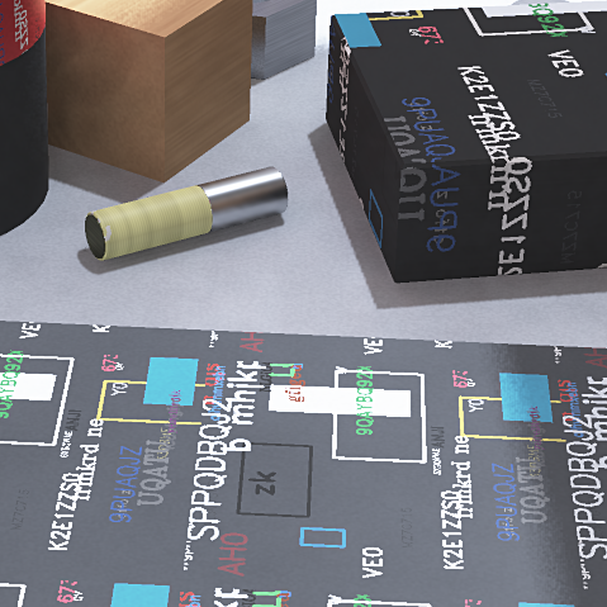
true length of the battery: 4.5 centimeters
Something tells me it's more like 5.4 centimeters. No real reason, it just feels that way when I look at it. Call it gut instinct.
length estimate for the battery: 4.5 centimeters
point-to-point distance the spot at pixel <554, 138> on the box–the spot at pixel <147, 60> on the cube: 9 centimeters
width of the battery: 1 centimeter
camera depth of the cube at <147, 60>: 48.5 centimeters
